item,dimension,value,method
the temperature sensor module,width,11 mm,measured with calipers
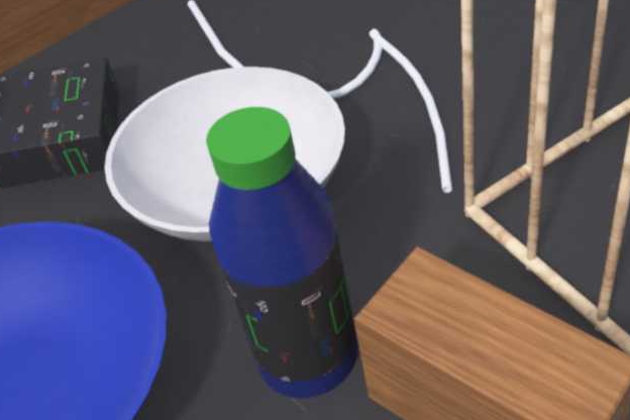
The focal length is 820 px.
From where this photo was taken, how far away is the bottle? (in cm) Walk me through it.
Actual size: about 4.7 cm
Opposite edges: (222, 271), (336, 233)
Apparent size = sqrt((336 - 222)^2 + (271 - 233)^2) = 120 px
Depth = focal length * actual size / apparent size = 820 * 4.7 / 120 = 32.1 cm
